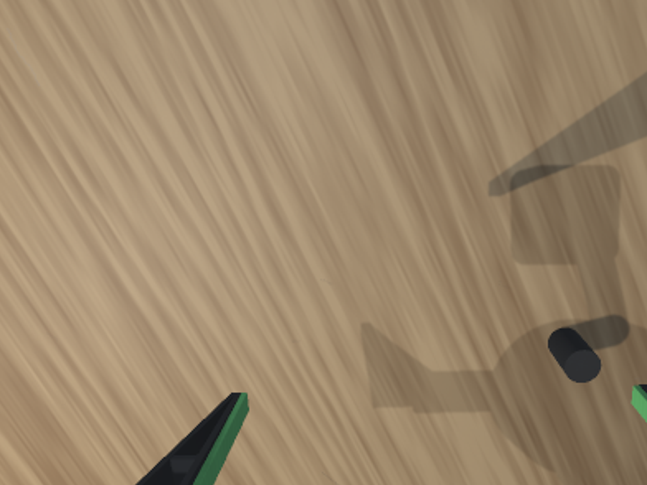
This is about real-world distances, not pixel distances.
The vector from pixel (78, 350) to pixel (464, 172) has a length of 0.21 meters.
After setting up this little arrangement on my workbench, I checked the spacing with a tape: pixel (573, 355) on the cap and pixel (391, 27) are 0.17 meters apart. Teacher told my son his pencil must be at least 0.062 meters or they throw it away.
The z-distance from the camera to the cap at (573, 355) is 0.24 meters.
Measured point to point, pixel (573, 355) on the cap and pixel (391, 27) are 0.17 meters apart.
